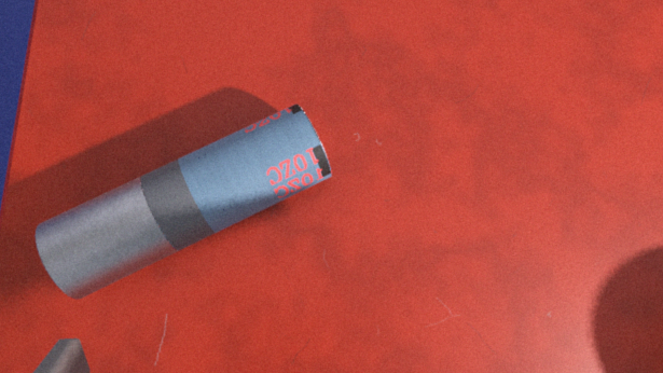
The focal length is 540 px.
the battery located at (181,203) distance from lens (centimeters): 12.7
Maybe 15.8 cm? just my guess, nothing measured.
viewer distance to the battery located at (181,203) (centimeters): 12.7
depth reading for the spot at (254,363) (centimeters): 14.5
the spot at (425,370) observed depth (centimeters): 14.8
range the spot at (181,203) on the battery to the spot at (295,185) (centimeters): 2.8
